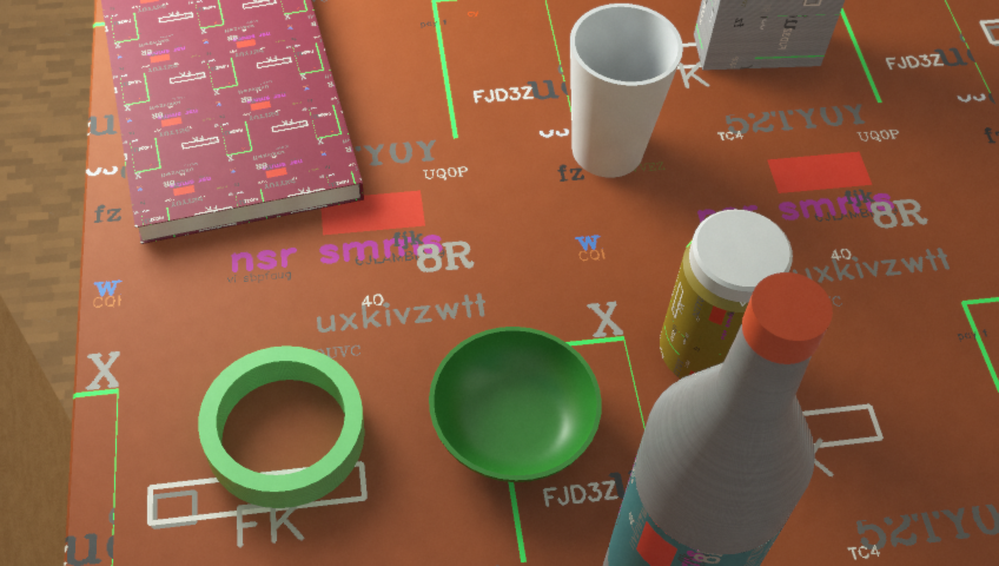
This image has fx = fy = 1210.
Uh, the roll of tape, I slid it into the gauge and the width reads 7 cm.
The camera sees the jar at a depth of 50 cm.
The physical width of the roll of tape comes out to 7 cm.
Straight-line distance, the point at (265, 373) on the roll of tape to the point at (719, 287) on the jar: 21 cm.
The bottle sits 37 cm from the camera.
